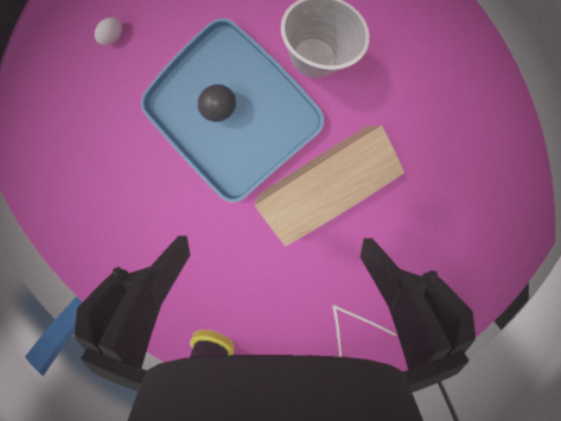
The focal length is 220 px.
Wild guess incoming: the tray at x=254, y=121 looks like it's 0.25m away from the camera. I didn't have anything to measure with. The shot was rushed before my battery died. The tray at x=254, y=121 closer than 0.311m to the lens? yep
